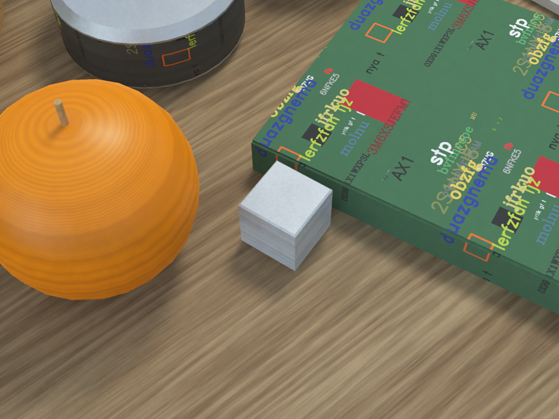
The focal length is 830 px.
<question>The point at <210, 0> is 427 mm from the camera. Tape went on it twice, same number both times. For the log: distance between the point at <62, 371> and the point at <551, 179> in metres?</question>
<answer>0.238</answer>
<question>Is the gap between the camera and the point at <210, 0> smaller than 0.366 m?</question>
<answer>no</answer>
